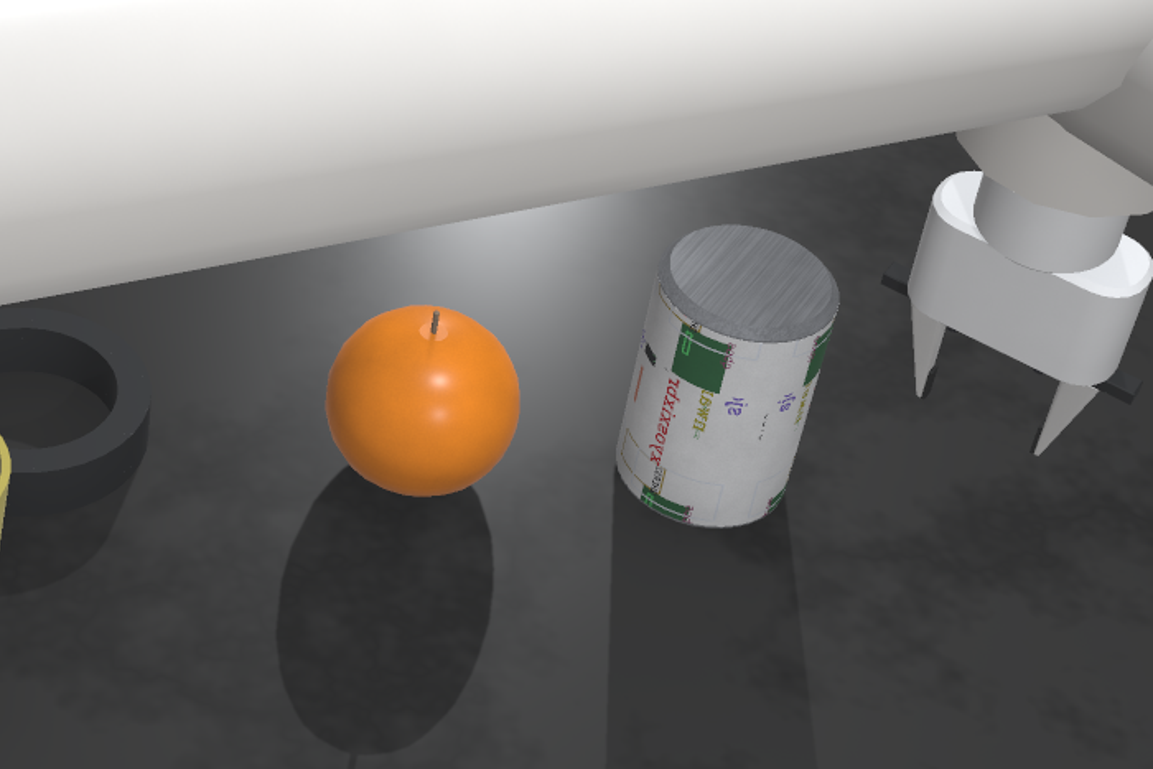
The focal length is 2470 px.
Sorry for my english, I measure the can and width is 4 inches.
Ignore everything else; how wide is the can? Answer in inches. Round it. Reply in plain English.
The stated value is 4 inches.

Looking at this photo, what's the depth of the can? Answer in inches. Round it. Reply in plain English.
54 inches from the camera.

